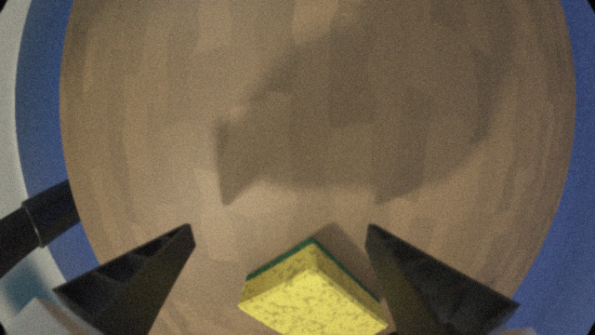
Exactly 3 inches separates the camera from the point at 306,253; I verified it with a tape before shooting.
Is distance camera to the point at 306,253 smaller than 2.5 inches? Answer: no
